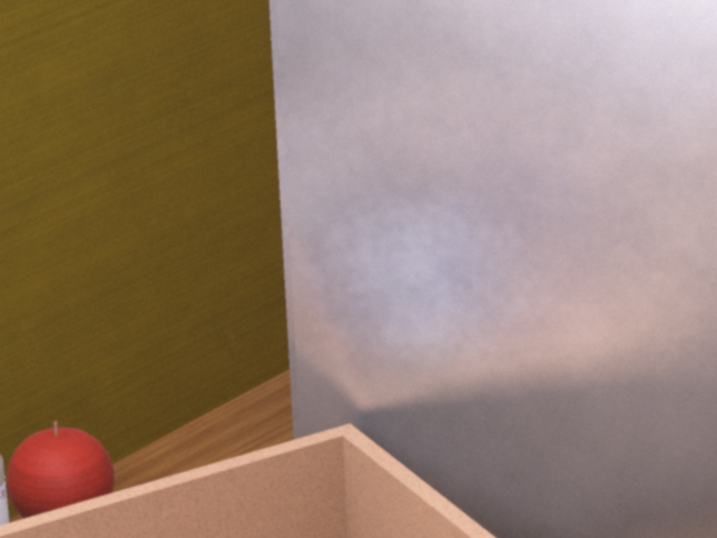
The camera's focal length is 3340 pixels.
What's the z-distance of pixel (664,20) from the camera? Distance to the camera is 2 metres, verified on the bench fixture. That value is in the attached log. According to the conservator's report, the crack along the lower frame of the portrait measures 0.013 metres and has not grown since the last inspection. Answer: 2 metres.
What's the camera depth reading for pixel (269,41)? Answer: 2.95 metres.
